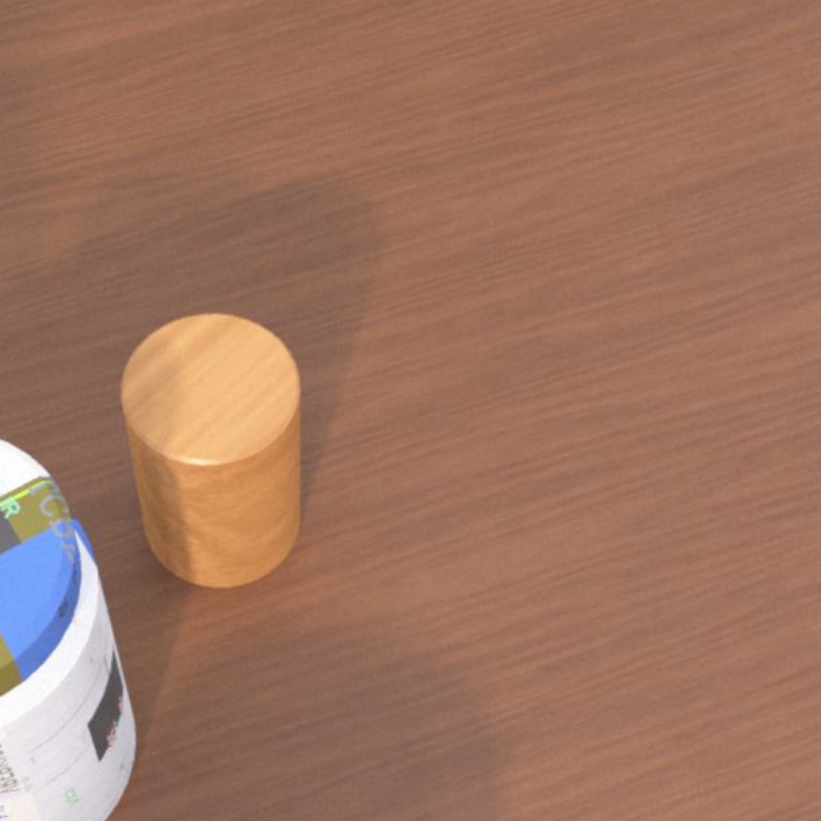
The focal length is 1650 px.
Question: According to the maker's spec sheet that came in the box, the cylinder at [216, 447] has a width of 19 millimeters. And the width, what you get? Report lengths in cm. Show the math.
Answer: True span ≈ 1.9 cm, as given
No estimate is needed, so the answer is 1.9 cm.
